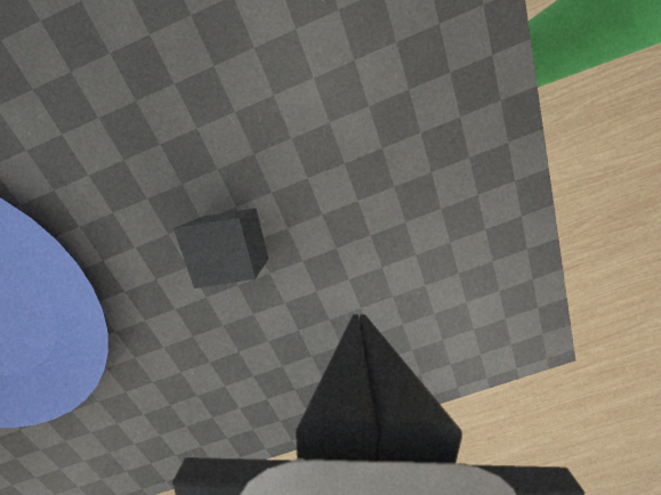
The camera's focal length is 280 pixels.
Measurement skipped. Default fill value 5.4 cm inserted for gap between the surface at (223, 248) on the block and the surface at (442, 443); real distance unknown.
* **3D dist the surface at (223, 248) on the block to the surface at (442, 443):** 17.2 cm
